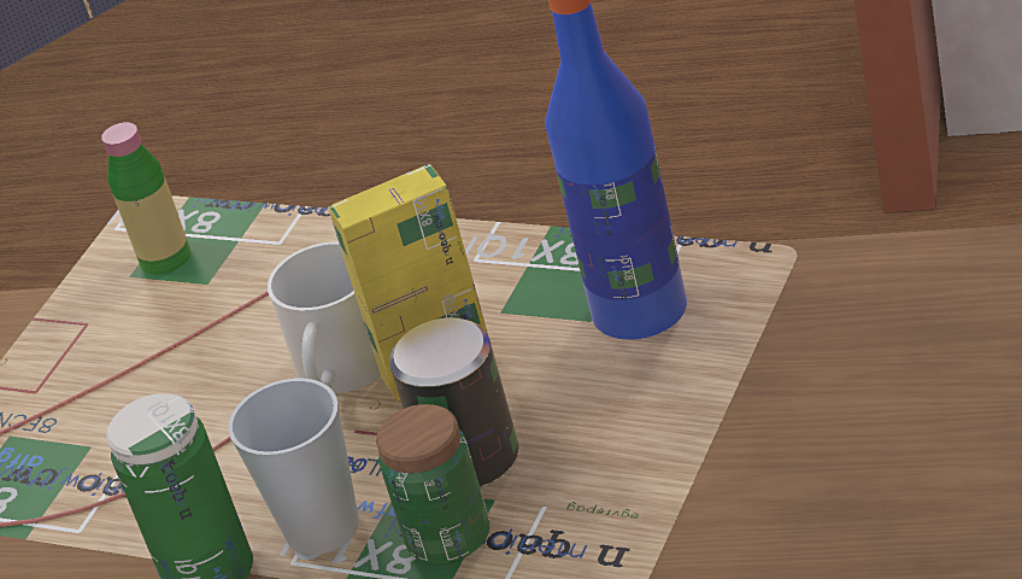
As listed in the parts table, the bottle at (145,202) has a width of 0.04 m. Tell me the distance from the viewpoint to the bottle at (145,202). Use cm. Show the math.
Real span ~ 4.0 cm (from the question)
Opposite edges: (118, 207), (168, 188)
Span in pixels = sqrt((168 - 118)**2 + (207 - 188)**2) = 53 px
Focal length ~ 2450 px
Depth = focal length * real span / span in pixels = 2450 * 4.0 / 53 = 184.9 cm
